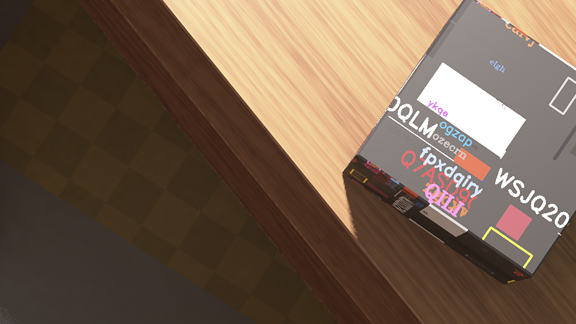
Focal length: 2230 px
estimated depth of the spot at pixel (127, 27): 126 centimetres
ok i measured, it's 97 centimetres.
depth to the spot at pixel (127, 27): 97 centimetres
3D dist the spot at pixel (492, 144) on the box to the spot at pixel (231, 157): 37 centimetres
